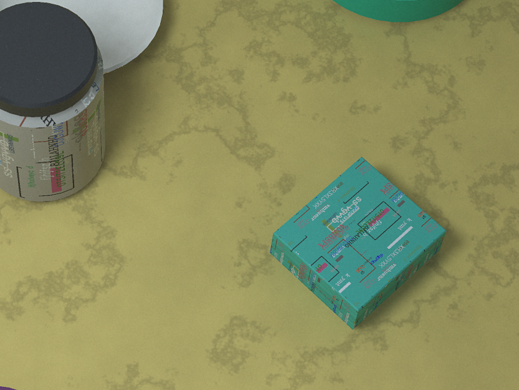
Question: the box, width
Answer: 3.5 inches.

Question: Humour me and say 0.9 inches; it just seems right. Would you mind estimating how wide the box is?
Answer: 3.5 inches.

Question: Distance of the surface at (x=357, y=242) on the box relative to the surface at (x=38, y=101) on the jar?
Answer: 9.1 inches.

